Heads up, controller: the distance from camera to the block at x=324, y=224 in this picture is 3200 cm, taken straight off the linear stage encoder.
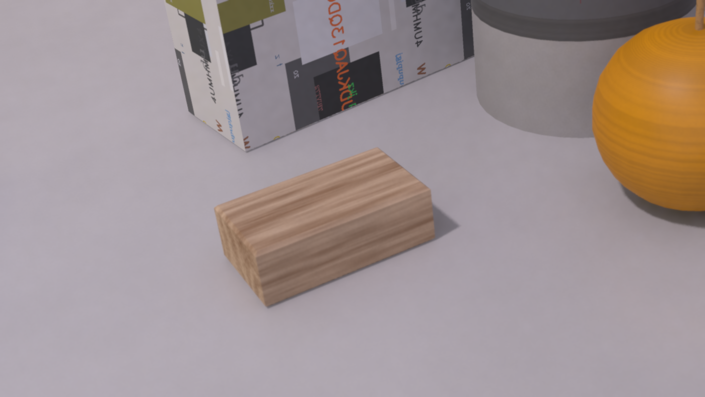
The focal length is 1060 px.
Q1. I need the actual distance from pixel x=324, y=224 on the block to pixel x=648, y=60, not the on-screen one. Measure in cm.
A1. 11.3 cm

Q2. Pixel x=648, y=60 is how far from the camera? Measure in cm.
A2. 32.9 cm

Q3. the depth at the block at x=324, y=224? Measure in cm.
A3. That 3200 cm doesn't fit this picture. I'd estimate 33.4 cm.

